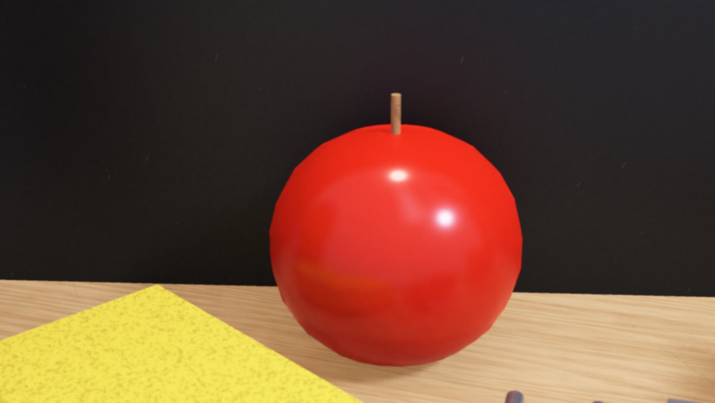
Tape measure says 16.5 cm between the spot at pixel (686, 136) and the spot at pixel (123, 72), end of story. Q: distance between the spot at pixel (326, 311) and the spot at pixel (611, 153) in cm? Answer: 10.3
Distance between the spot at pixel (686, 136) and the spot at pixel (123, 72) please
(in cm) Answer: 16.5
